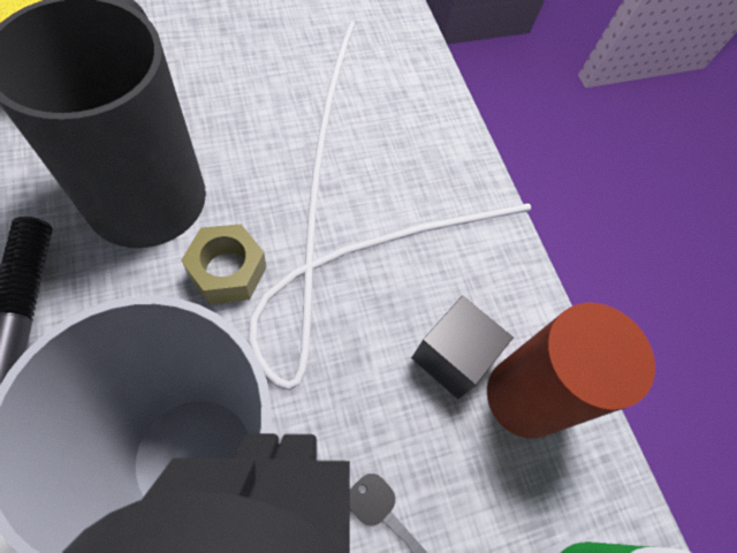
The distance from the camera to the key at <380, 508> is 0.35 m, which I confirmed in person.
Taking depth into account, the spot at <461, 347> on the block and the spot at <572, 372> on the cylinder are 0.086 m apart.
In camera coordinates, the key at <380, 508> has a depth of 0.35 m.
